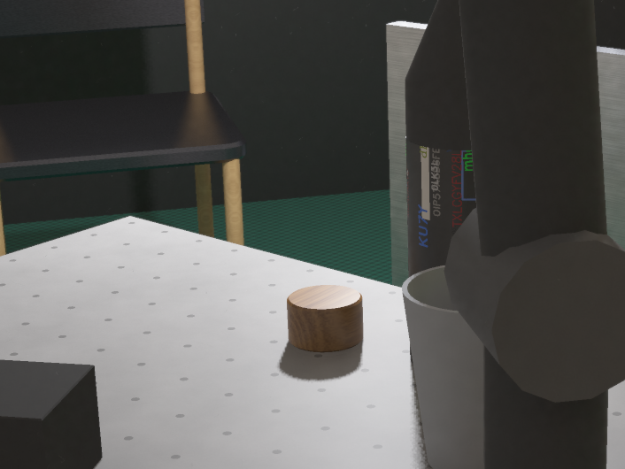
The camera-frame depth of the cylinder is 1081 mm.
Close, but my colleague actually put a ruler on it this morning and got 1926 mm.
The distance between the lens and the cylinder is 1926 mm.
